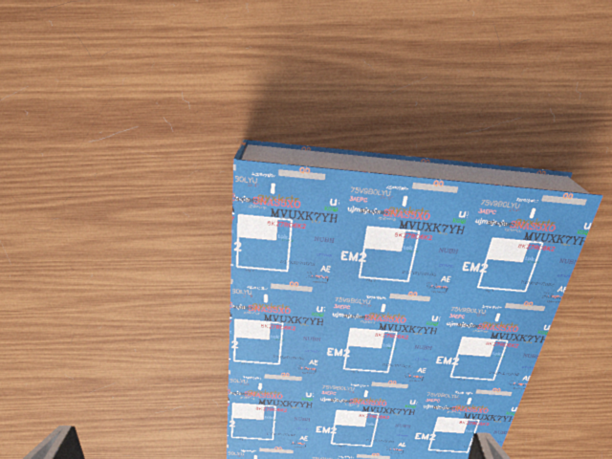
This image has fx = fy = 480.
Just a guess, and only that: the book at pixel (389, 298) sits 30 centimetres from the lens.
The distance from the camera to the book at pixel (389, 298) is 22.5 centimetres.
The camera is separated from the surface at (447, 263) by 21.6 centimetres.
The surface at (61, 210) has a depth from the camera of 24 centimetres.
